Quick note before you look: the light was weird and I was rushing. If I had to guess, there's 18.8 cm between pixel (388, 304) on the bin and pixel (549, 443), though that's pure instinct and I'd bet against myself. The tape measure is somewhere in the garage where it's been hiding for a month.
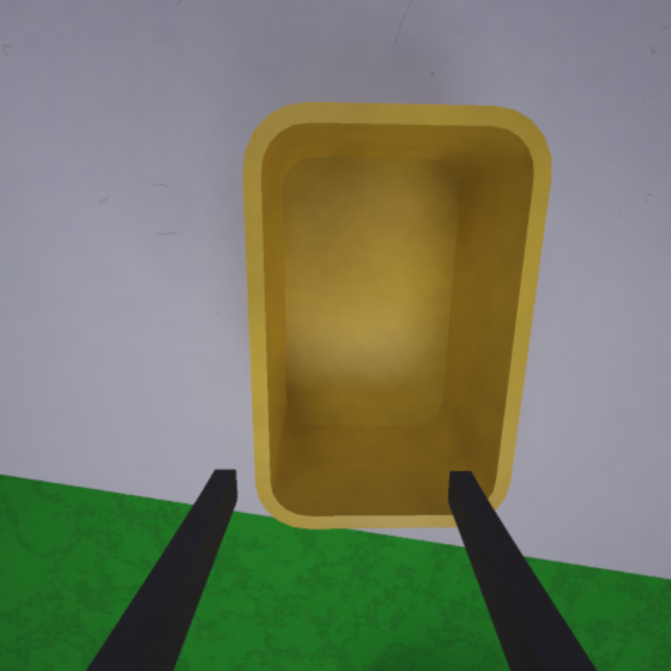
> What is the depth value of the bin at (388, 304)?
about 25.2 cm
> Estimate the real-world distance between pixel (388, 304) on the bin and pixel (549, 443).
about 14.3 cm
